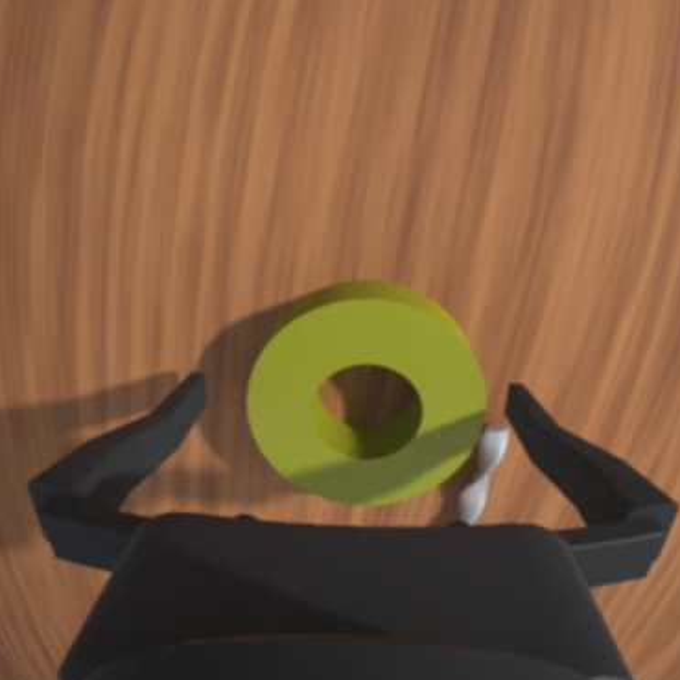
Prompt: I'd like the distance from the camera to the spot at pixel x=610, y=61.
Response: 118 mm

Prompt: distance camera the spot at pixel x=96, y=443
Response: 104 mm

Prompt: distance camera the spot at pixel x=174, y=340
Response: 158 mm

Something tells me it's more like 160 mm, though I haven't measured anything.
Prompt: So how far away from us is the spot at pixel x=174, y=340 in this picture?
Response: 158 mm

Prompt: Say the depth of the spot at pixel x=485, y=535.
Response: 71 mm

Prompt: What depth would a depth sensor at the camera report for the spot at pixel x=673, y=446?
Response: 168 mm

